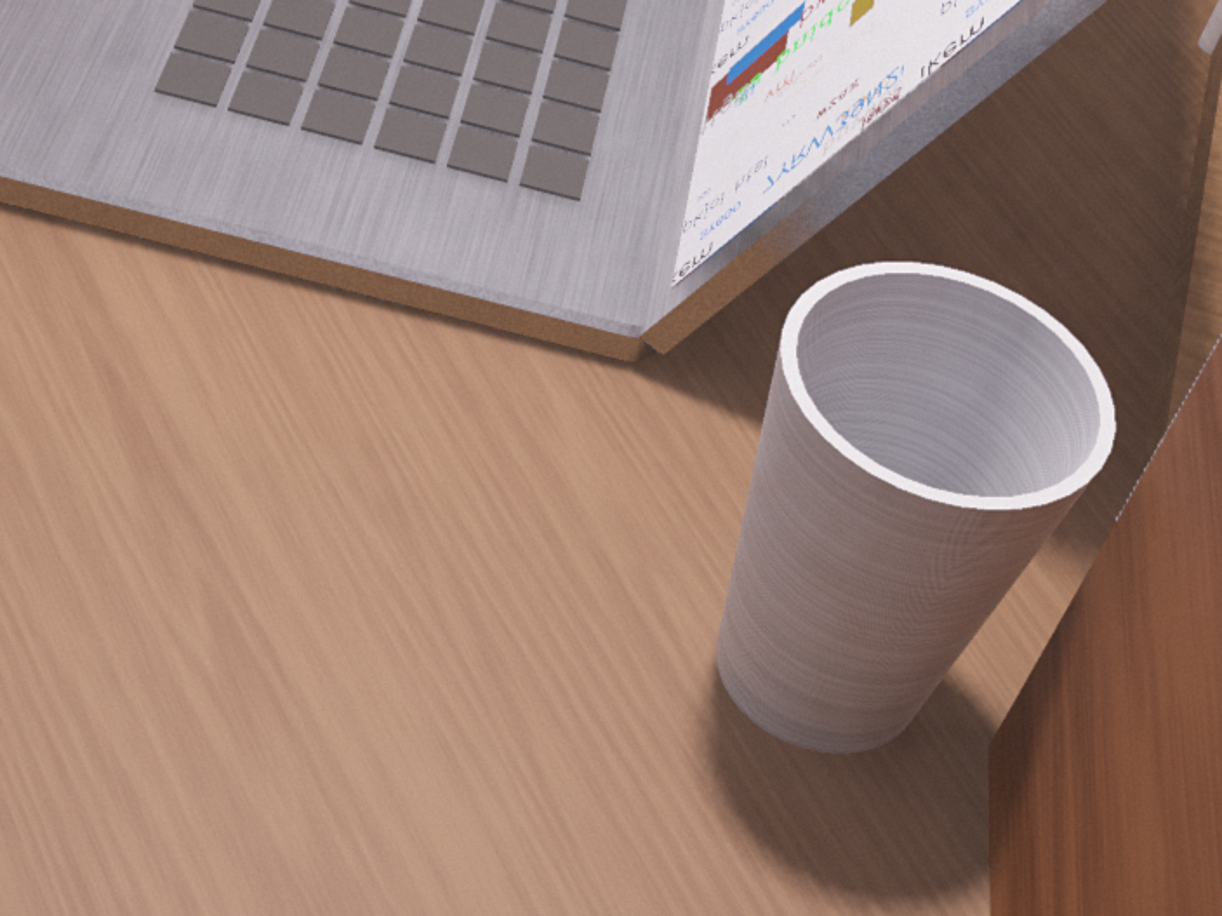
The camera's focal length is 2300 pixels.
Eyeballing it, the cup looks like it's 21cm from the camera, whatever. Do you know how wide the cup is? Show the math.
Depth ≈ 45.3 cm
Opposite edges: (765, 416), (1003, 594)
Size in the image = √((1003 − 765)² + (594 − 416)²) = 297 px
Real size = depth × size in the image / focal length = 45.3 × 297 / 2300 = 5.8 cm
